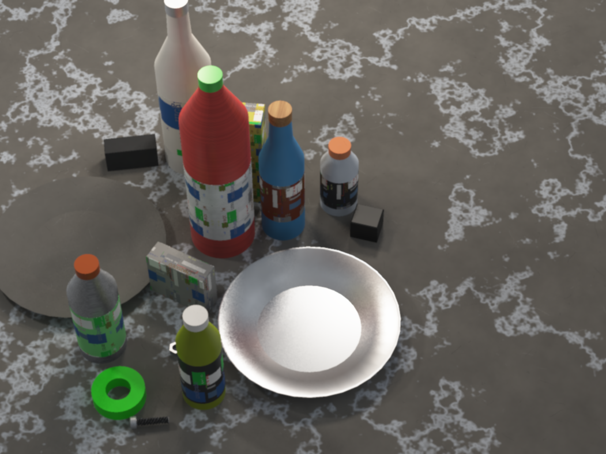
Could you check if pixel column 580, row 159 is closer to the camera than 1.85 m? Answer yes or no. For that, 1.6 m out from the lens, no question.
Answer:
yes
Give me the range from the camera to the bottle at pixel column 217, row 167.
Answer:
1.4 m from the camera.
